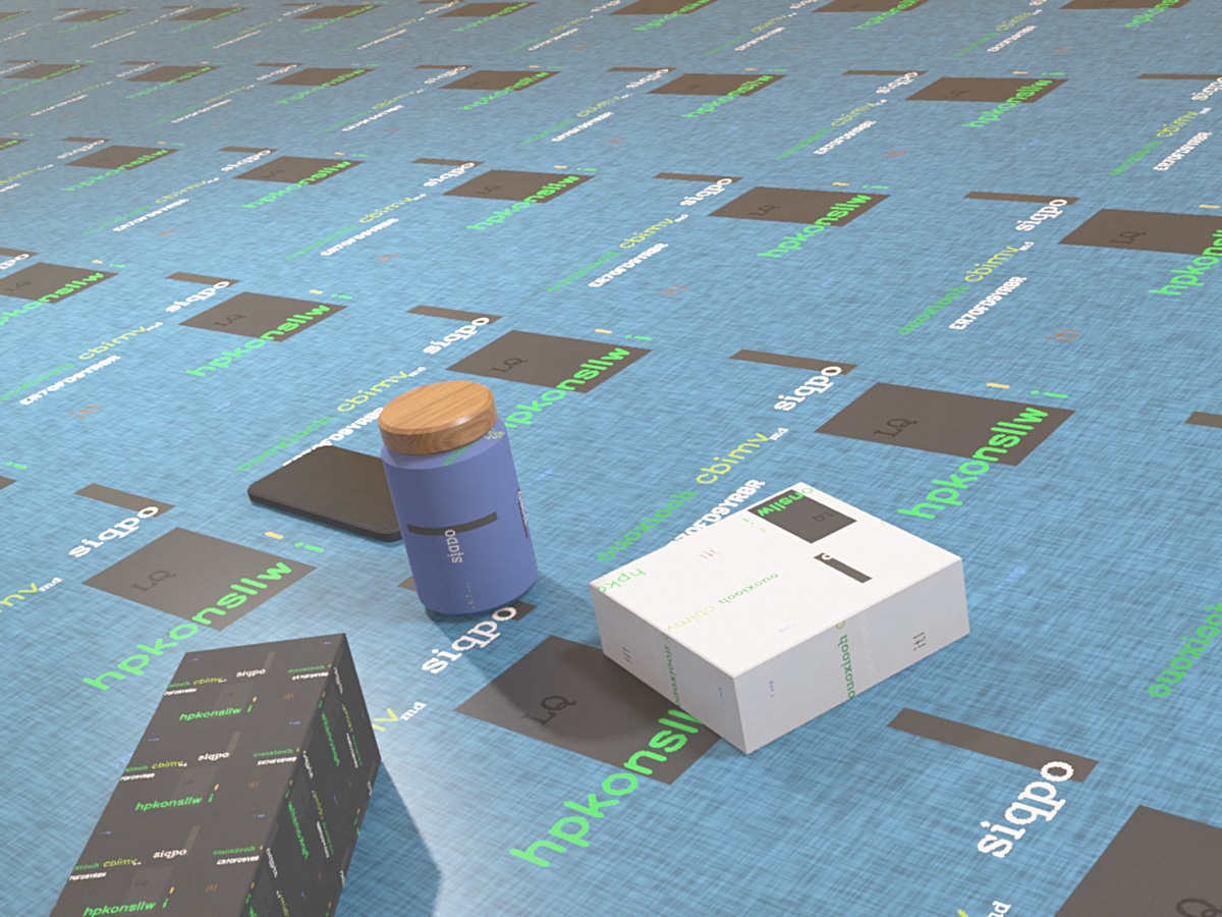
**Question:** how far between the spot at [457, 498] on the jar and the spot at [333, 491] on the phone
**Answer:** Approximately 20.8 cm

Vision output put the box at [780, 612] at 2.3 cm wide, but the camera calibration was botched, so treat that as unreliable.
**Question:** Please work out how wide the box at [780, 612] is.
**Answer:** Approximately 14.7 cm

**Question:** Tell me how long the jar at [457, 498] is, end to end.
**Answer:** Approximately 12.2 cm

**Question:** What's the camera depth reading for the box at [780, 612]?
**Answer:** Approximately 78.3 cm

